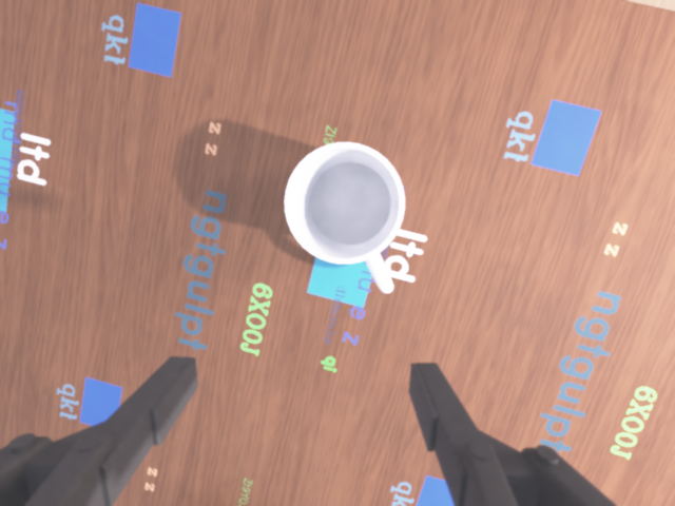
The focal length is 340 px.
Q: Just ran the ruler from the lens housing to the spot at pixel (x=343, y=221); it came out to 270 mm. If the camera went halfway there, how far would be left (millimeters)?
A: 135 mm
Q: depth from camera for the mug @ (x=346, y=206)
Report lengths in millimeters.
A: 268 mm
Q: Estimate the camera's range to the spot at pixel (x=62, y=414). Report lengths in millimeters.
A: 322 mm
